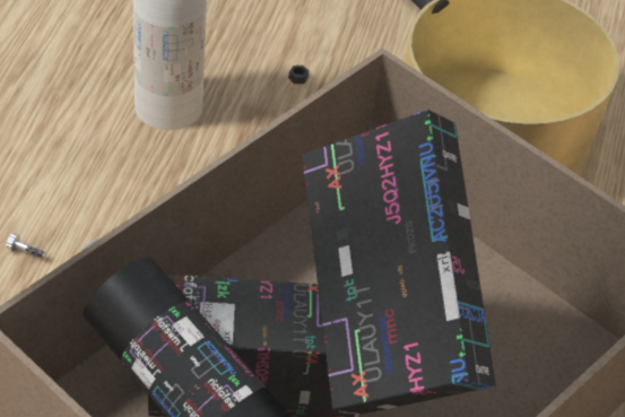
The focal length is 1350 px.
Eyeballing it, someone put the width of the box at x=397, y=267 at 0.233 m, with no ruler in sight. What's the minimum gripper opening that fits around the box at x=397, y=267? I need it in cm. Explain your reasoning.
Distance: about 87.1 cm
Edges: (316, 274), (473, 249)
Span in the image = sqrt((473 - 316)^2 + (274 - 249)^2) = 159 px
Real span = distance * span in the image / focal length = 87.1 * 159 / 1350 = 10.3 cm
